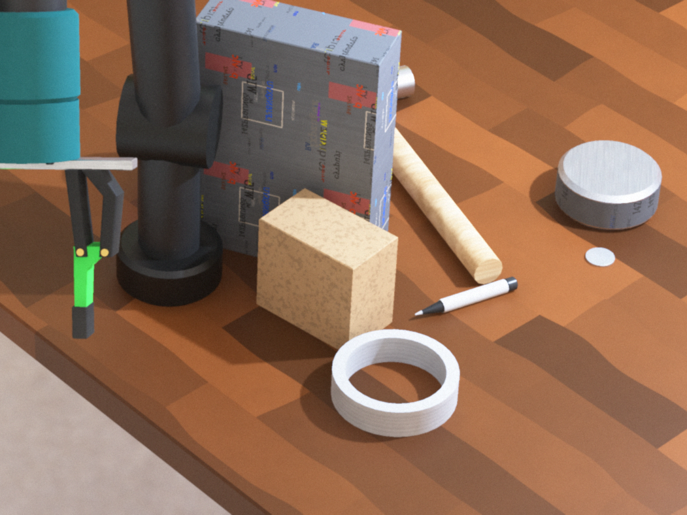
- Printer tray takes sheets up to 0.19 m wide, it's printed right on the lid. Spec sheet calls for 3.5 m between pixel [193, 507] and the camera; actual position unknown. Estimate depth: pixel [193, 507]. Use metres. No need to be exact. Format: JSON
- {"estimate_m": 3}
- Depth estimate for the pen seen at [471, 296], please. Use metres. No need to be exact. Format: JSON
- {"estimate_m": 2.1}
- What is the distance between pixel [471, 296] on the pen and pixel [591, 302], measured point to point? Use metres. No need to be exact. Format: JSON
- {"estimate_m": 0.1}
